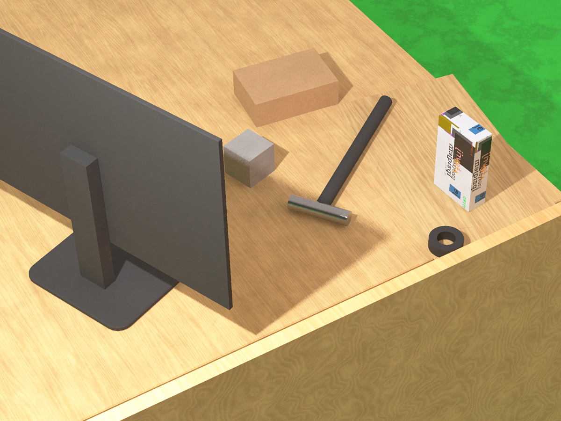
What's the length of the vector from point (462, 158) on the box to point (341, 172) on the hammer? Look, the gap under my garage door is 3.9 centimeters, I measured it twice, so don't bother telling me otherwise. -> It's about 23 centimeters.
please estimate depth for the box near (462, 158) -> Looks like 235 centimeters.
